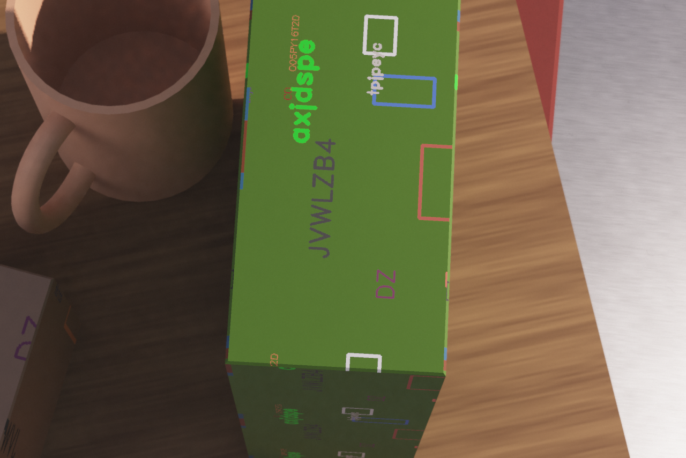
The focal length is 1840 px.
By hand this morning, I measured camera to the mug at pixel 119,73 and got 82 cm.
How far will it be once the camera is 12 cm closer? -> That comes to 70 cm.
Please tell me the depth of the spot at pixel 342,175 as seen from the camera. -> It's 58.5 cm away.
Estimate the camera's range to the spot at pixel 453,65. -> The camera is 59.5 cm from the spot at pixel 453,65.
